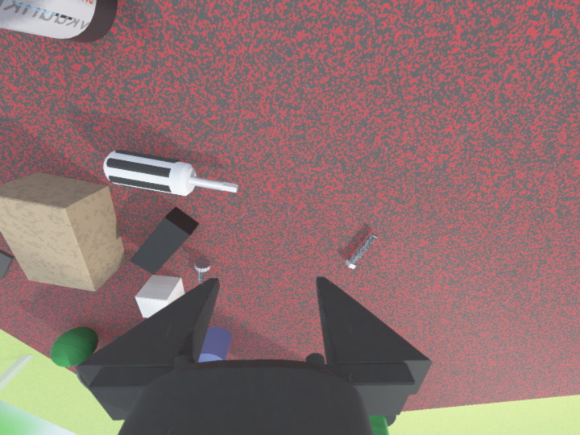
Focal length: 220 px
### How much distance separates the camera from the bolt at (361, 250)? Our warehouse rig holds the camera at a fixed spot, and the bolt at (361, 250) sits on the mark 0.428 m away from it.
0.428 m

